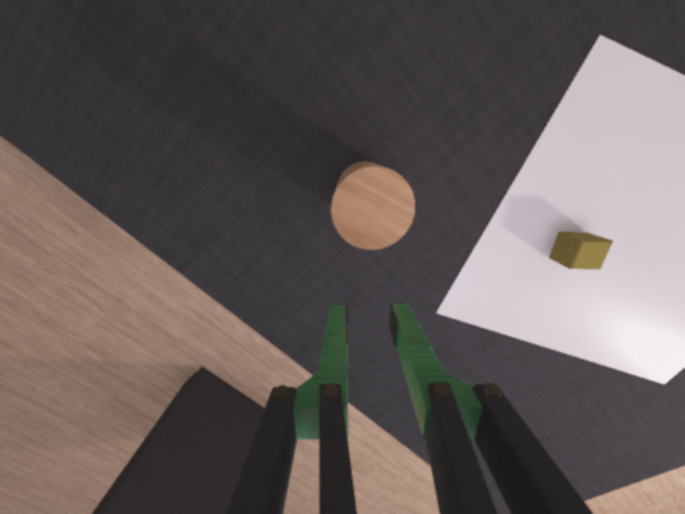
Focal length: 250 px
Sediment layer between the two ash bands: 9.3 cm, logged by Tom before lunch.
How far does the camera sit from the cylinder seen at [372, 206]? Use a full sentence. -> Measured from the camera, the cylinder seen at [372, 206] is 13.6 cm away.
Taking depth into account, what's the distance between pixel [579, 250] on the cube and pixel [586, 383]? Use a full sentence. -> The 3D distance between pixel [579, 250] on the cube and pixel [586, 383] comes to 19.8 cm.
